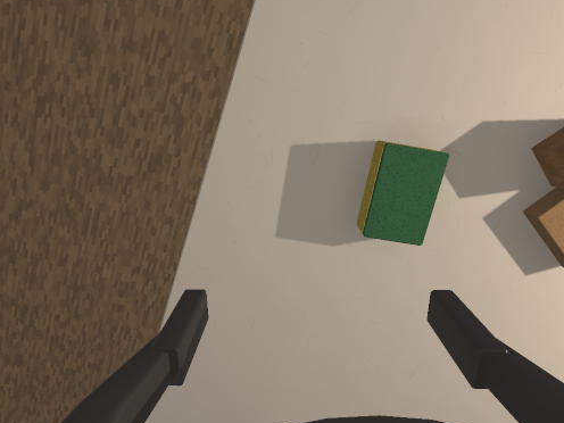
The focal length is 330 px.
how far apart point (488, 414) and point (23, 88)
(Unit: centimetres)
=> 140.1
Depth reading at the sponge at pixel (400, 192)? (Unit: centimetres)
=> 35.2
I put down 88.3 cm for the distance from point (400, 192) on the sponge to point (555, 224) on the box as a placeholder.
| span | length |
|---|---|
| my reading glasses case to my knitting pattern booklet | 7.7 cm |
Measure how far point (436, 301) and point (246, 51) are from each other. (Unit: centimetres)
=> 32.8
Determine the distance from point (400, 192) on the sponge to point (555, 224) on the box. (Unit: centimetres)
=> 19.2
